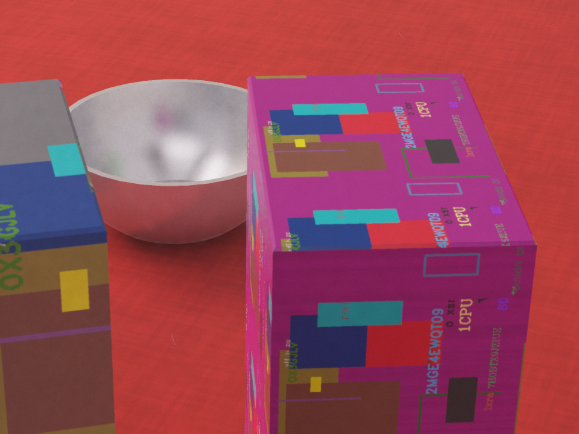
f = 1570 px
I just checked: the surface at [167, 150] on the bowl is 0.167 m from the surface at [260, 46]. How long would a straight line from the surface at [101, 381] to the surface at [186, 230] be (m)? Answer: Straight-line distance, the surface at [101, 381] to the surface at [186, 230]: 0.36 m.
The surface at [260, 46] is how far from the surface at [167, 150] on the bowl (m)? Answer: Measured point to point, the surface at [167, 150] on the bowl and the surface at [260, 46] are 0.167 m apart.
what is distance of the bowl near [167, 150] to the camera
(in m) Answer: In camera coordinates, the bowl near [167, 150] has a depth of 0.74 m.
